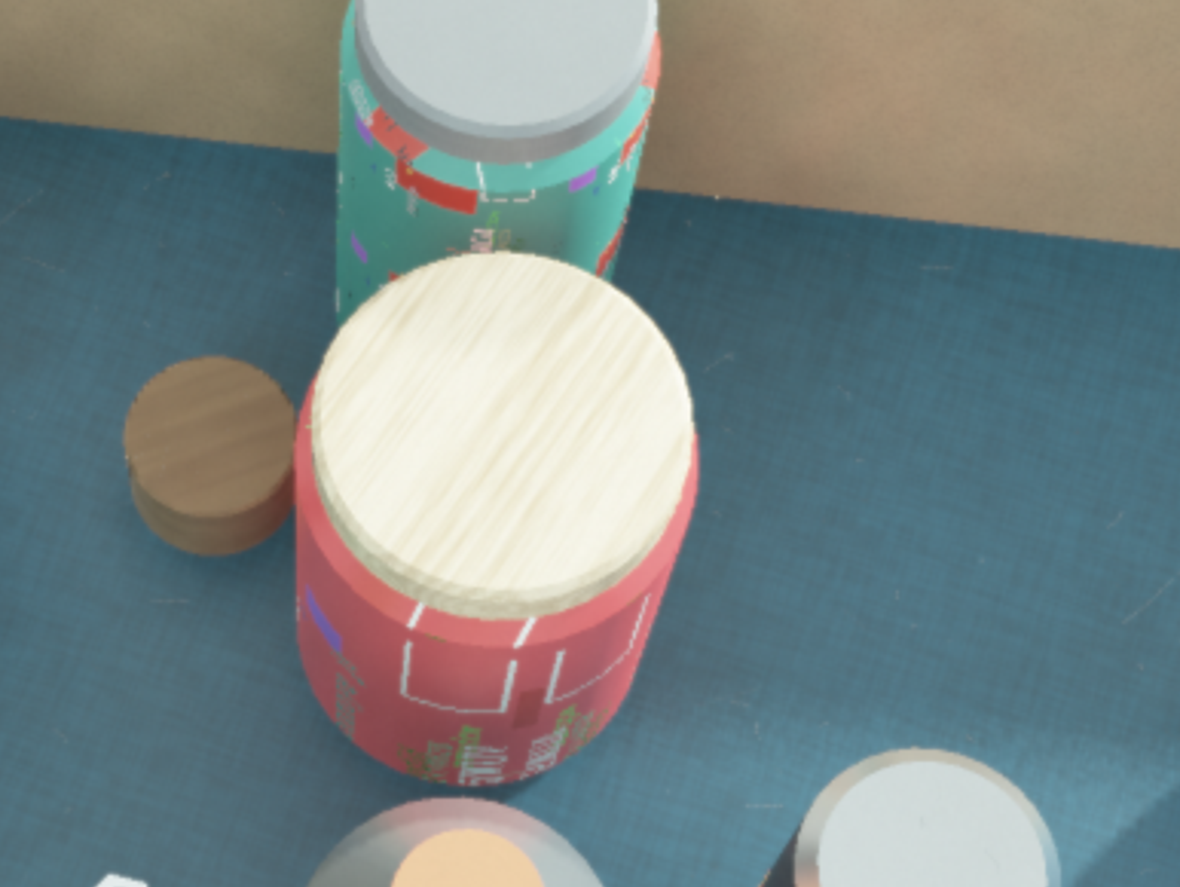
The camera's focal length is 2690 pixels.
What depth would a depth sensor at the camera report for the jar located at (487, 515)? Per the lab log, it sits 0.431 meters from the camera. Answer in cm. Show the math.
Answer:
Depth ≈ 43.1 cm, as given
Answer: 43.1 cm
